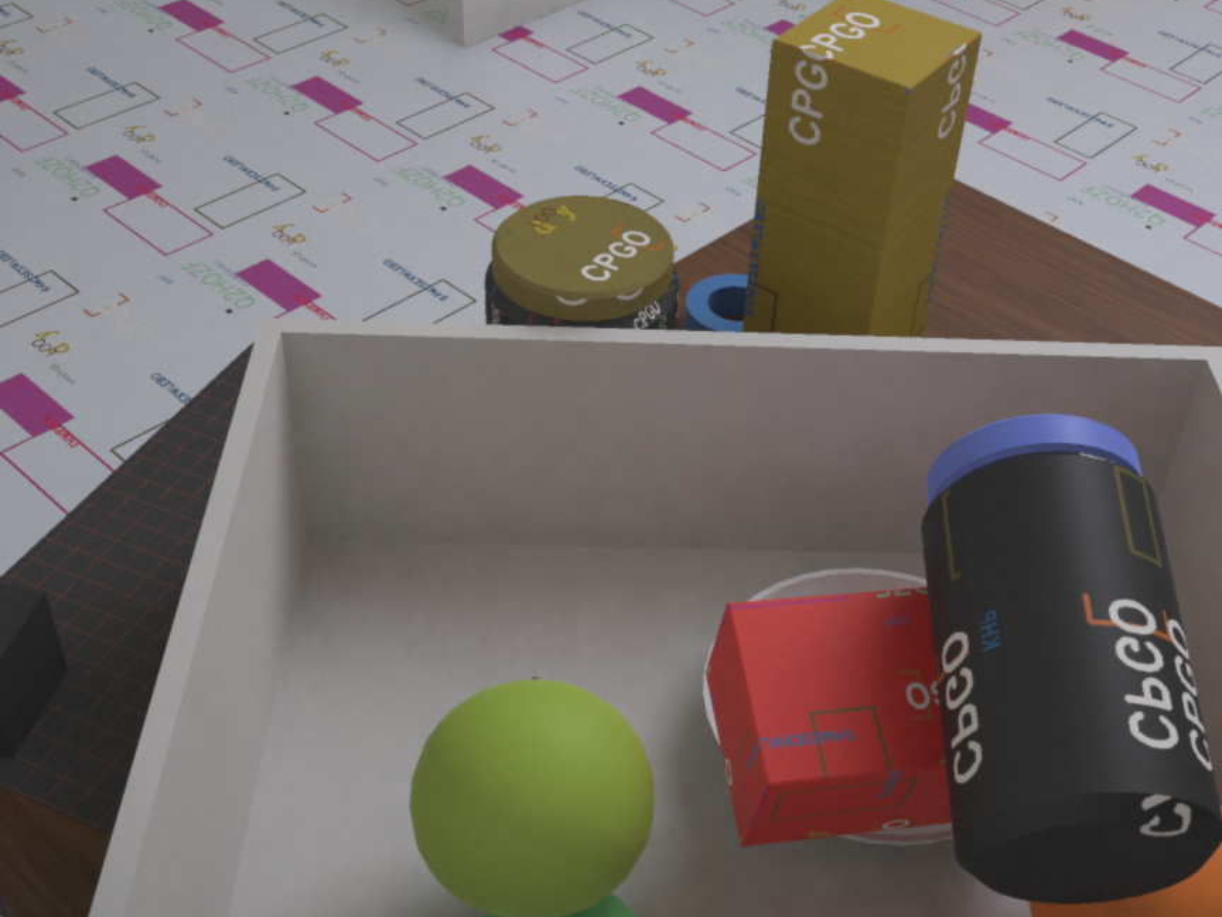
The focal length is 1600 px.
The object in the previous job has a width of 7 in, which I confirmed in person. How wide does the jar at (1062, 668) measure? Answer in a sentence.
That'd be about 3 in.
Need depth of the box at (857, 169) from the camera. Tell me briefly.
About 27.7 in.
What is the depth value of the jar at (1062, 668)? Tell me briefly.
Approximately 18.4 in.
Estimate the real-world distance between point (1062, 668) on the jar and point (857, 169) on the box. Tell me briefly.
Around 12 in, point to point.
